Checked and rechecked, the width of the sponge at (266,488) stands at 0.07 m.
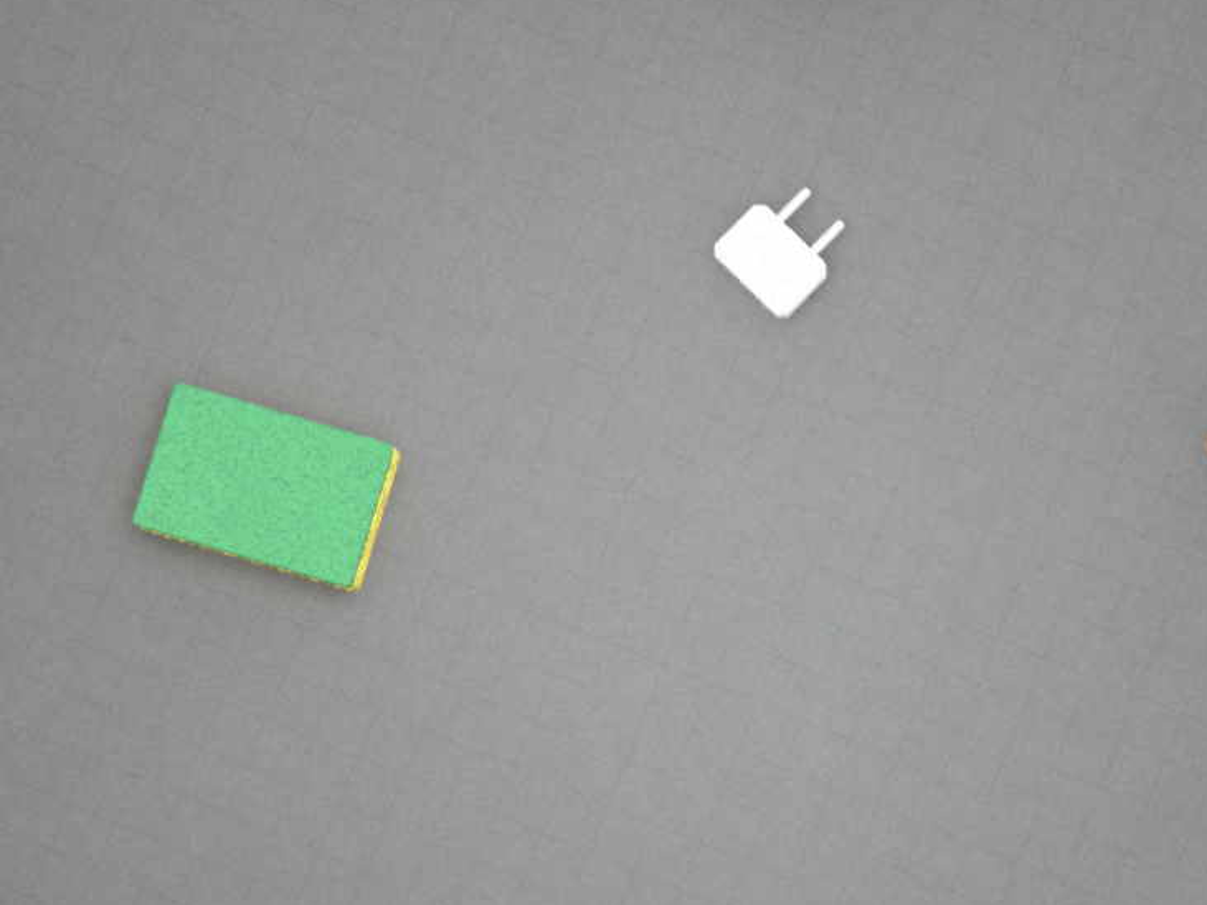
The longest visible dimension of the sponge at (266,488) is 0.11 m.
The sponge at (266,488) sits 2.07 m from the camera.
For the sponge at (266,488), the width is 0.07 m.
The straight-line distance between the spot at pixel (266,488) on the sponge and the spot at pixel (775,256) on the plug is 0.27 m.
